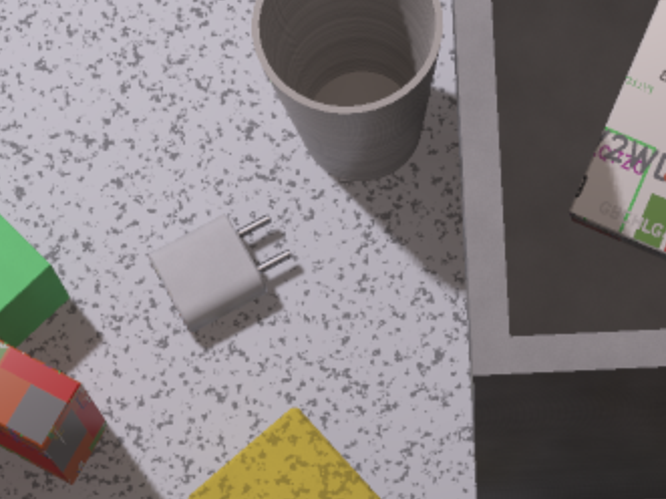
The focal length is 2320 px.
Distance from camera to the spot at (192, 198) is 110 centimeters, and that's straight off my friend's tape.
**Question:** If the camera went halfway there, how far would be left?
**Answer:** 55 centimeters

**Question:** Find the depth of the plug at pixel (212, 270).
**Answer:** About 106.6 centimeters

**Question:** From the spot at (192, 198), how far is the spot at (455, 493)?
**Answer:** About 18.9 centimeters

